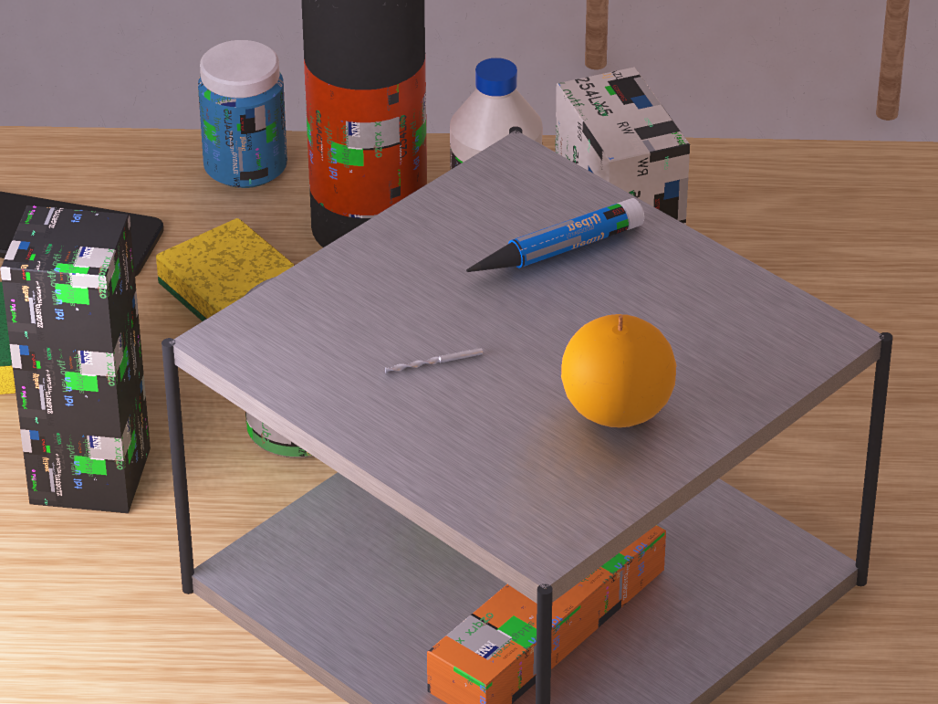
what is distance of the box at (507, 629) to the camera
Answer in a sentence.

The z-distance from the camera to the box at (507, 629) is 6.5 ft.

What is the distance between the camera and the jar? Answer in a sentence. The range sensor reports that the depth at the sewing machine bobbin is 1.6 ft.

The jar is at a depth of 7.8 ft.

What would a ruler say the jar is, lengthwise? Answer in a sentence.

The true length of the jar, not its pixel size, is 0.4 ft.

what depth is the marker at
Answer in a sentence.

The camera sees the marker at a depth of 6.6 ft.

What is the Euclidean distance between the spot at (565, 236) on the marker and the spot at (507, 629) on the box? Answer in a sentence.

As the crow flies, the spot at (565, 236) on the marker to the spot at (507, 629) on the box is 0.8 ft.

